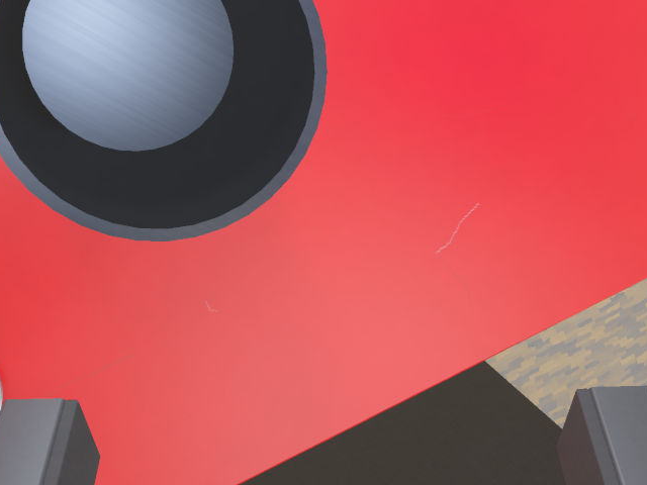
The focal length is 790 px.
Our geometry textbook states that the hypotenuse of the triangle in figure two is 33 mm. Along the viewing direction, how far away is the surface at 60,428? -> 110 mm
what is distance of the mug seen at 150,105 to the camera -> 272 mm
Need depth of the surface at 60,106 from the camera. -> 264 mm
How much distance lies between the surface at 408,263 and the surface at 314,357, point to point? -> 55 mm
